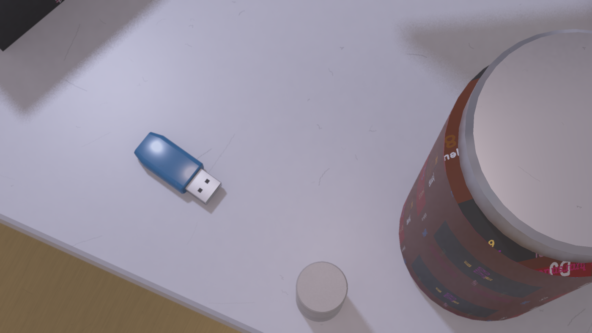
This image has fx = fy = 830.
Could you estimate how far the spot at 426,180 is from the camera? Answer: About 29.8 cm
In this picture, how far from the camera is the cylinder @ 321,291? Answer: About 34 cm
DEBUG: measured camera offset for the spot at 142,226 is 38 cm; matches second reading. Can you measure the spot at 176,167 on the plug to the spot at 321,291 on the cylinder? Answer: About 9.1 cm
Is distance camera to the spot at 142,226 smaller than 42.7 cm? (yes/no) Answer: Yes
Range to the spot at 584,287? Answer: About 37.2 cm
